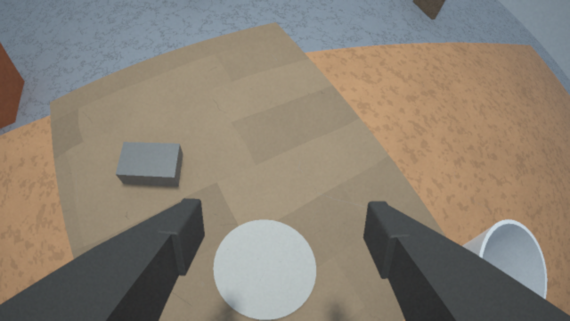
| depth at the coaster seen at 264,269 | 0.223 m. |
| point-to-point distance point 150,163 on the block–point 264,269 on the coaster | 0.135 m. |
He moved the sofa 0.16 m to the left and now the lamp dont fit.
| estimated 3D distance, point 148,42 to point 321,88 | 1.491 m. |
